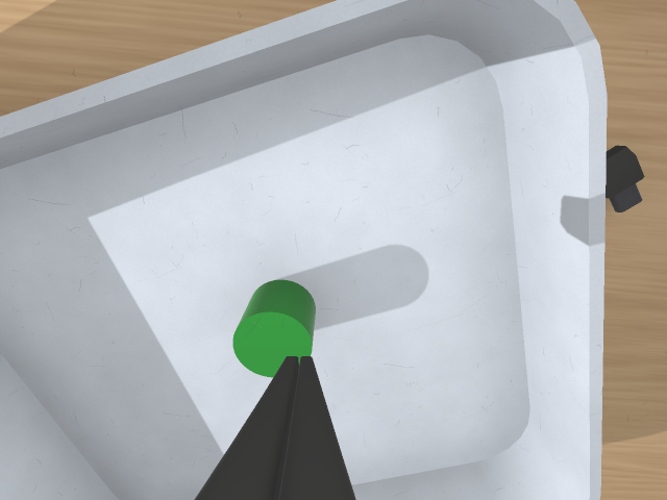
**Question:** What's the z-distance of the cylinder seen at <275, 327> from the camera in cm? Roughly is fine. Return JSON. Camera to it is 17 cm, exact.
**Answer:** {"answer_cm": 17}

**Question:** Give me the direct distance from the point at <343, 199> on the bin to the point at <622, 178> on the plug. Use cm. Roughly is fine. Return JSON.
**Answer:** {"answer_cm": 15}

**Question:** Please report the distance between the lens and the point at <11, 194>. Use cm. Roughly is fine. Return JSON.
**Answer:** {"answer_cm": 18}

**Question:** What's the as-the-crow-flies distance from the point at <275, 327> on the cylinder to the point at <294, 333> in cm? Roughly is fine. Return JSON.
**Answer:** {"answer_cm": 1}

